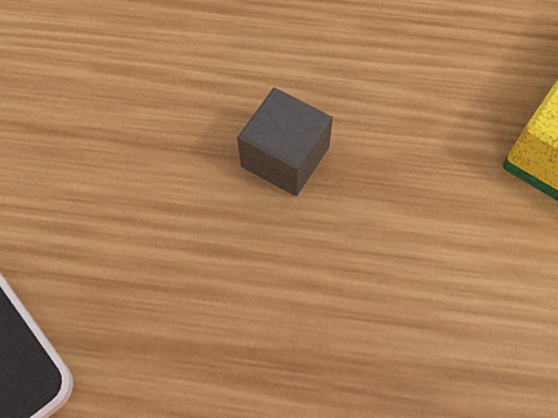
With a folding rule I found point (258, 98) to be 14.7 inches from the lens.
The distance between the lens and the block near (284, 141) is 12.7 inches.
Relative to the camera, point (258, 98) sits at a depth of 14.7 inches.
